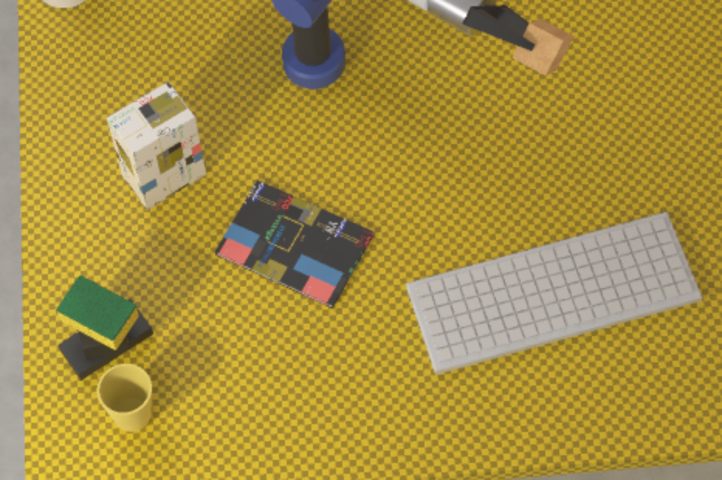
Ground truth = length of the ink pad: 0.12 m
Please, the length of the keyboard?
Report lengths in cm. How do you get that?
Depth ≈ 295.4 cm
Endpoints: (420, 329), (684, 255)
Size in pixels = √((684 - 420)² + (329 - 255)²) = 274 px
Focal length ≈ 2280 px
Real size = depth · size in pixels / focal length = 295.4 · 274 / 2280 = 35.5 cm
